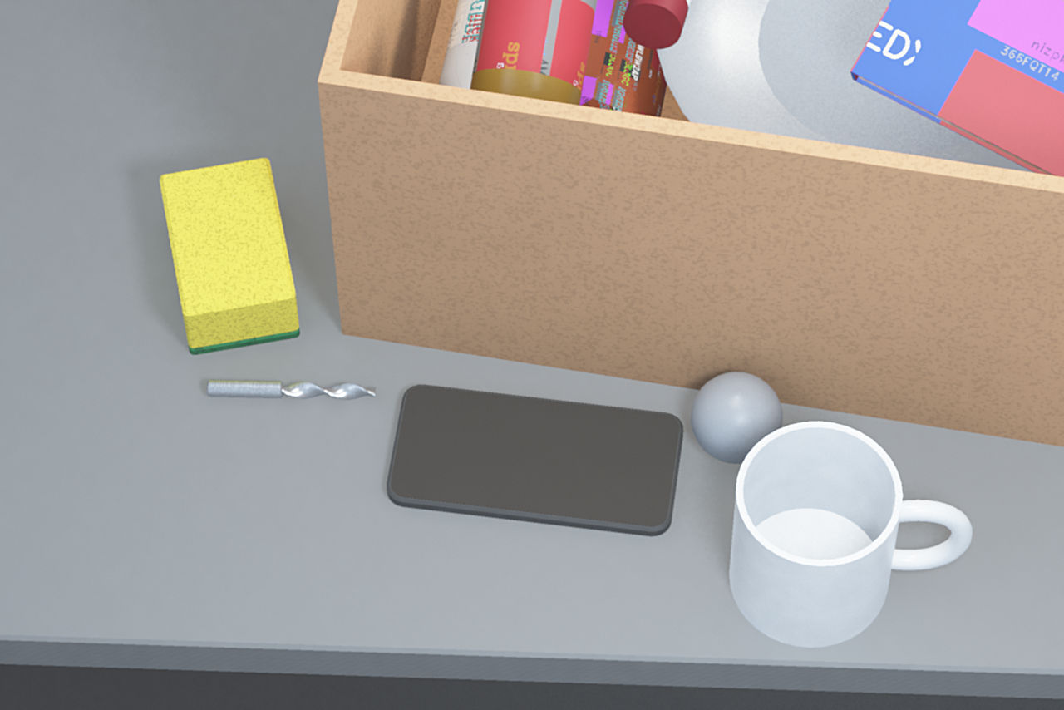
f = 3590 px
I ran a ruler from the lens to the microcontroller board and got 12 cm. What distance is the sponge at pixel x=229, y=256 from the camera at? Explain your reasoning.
Physical size ≈ 5.7 cm
Edge pixels: (175, 265), (285, 246)
Apparent size = √((285 − 175)² + (265 − 246)²) = 112 px
Distance from the camera = focal length × physical size ÷ apparent size = 3590 × 5.7 ÷ 112 = 182.7 cm
